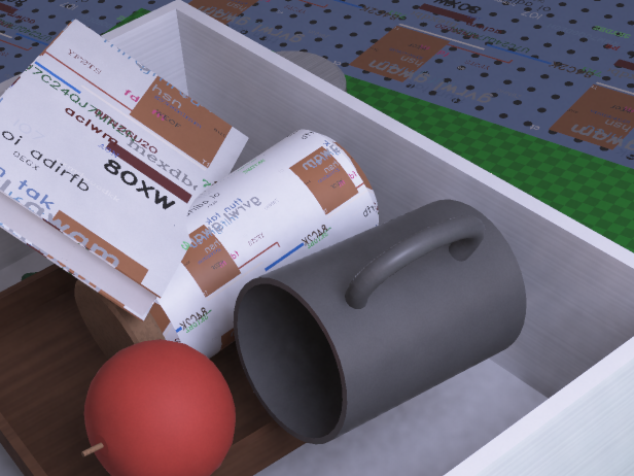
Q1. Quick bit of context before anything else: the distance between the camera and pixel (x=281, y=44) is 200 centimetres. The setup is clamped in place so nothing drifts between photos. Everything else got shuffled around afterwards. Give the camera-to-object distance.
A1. 200 centimetres

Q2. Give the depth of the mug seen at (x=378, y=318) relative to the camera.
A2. around 49.6 centimetres

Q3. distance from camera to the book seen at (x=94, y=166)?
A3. around 56.2 centimetres

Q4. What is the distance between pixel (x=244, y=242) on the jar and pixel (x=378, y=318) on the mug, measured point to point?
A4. around 9 centimetres

